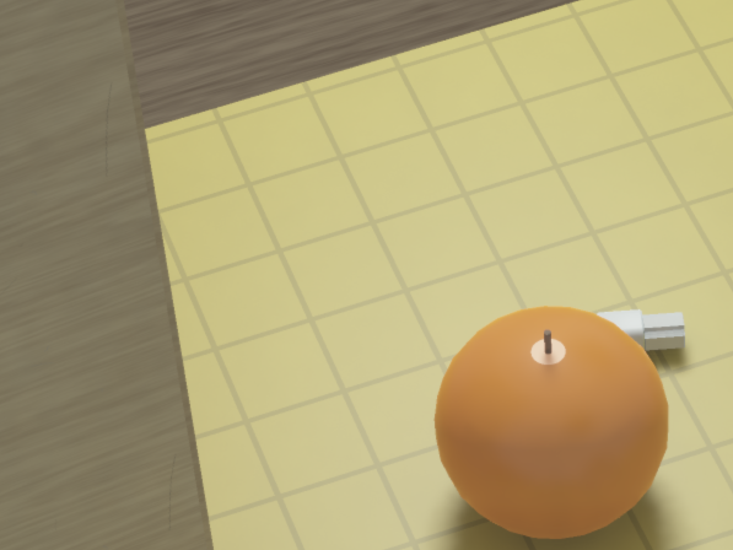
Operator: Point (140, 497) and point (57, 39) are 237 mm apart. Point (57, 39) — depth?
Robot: 1129 mm
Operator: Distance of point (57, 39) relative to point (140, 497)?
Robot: 237 mm
